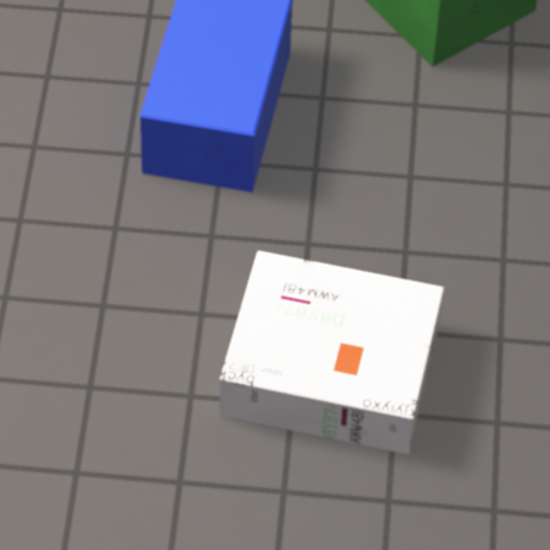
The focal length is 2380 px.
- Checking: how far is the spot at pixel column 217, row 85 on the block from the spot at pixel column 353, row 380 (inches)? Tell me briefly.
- ~6.5 in
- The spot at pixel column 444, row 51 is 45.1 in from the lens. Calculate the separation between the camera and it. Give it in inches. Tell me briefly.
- 45.1 in, as you mentioned.
